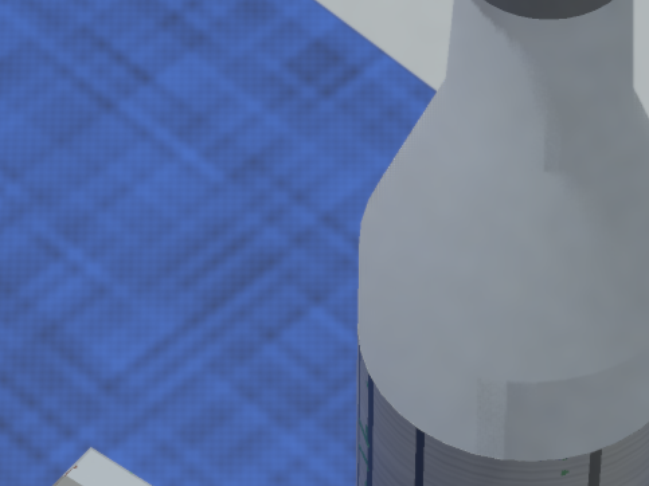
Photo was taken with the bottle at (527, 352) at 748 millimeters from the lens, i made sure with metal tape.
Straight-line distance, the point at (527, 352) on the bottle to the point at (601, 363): 11 millimeters.
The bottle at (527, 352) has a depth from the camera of 748 millimeters.
